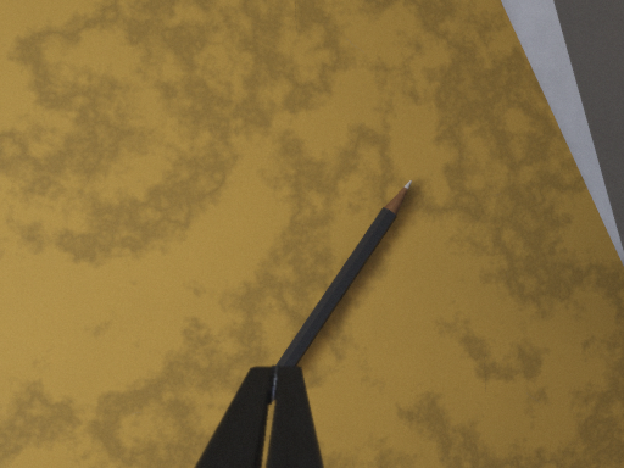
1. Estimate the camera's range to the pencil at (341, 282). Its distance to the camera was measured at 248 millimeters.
248 millimeters
